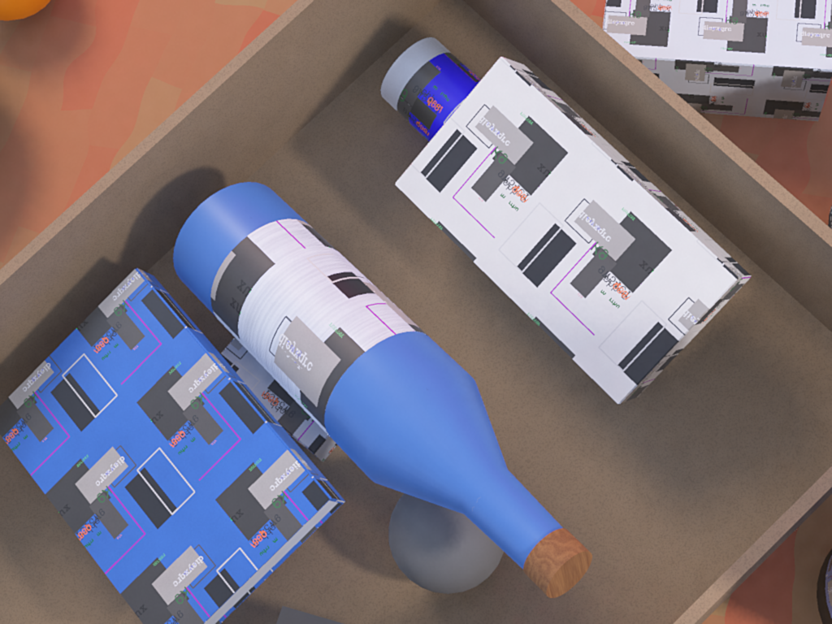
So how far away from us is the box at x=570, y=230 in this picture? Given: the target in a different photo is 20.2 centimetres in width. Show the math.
Real size: about 10.0 cm
Opposite edges: (507, 294), (629, 163)
Apparent size = sqrt((629 - 507)^2 + (294 - 163)^2) = 179 px
Focal length: about 1510 px
Depth = focal length * real size / apparent size = 1510 * 10.0 / 179 = 84.4 cm
